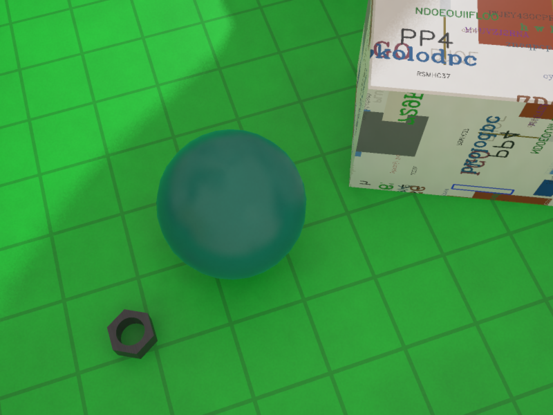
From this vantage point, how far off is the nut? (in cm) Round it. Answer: About 25 cm.
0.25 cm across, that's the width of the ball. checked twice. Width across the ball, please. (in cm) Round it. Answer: That 0.25 cm doesn't fit this picture. I'd estimate 5 cm.
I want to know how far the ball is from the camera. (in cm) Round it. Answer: About 22 cm.
